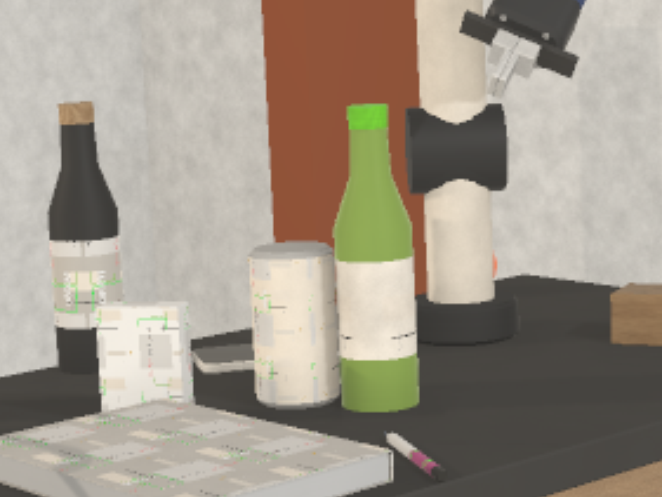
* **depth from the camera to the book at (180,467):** 119.9 centimeters
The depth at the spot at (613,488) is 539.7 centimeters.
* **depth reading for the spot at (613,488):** 539.7 centimeters
